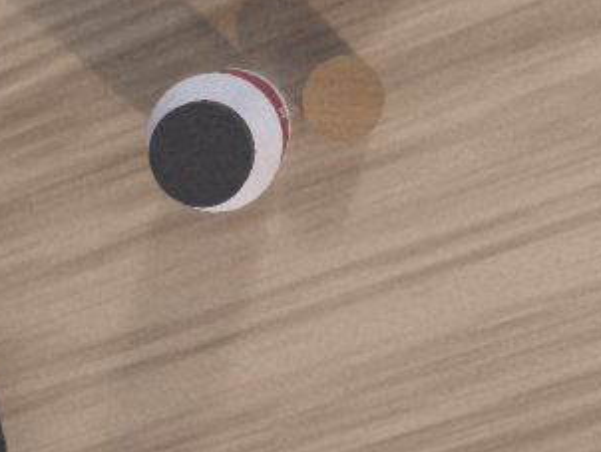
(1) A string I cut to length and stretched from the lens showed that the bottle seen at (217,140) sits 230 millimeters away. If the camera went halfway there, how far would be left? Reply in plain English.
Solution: That would be 115 millimeters.
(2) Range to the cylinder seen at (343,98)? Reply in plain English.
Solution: That's 297 millimeters.
